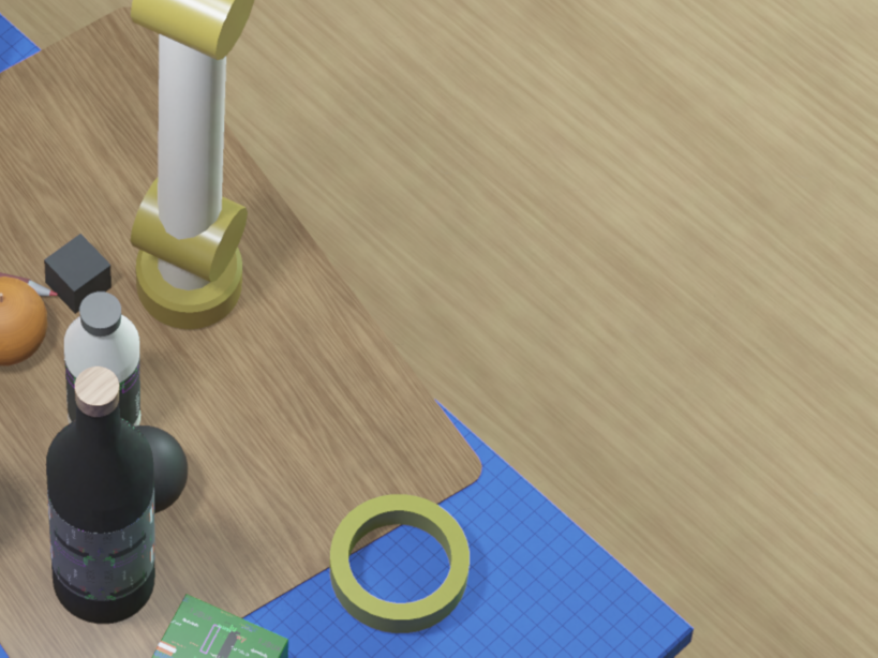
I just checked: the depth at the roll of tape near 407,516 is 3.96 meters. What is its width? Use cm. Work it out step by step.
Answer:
Depth = 396.0 cm (your figure)
Opposite edges: (329, 563), (469, 563)
Size in the image = 469 - 329 = 140 px
Focal length ≈ 4930 px
True size = depth * size in the image / focal length = 396.0 * 140 / 4930 = 11.2 cm
